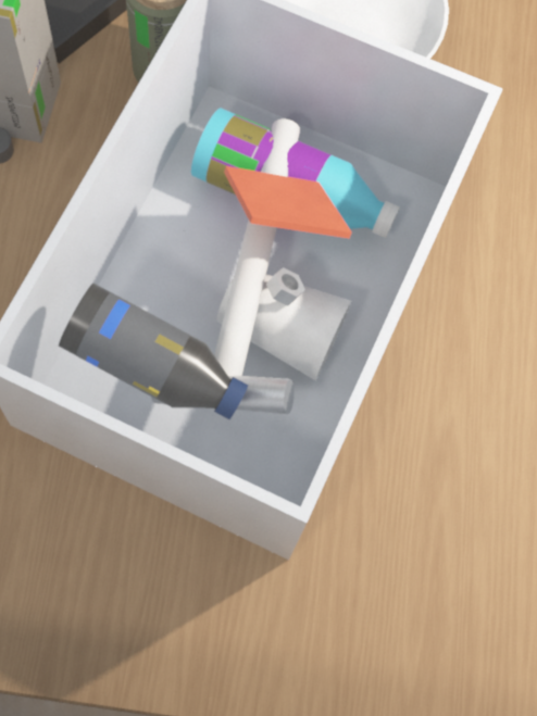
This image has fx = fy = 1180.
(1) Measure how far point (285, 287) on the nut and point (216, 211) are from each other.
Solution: roughly 152 millimetres
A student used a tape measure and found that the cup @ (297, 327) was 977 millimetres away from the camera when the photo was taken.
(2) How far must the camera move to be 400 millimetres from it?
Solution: 577 millimetres
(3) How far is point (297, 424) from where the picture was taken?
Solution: roughly 1022 millimetres
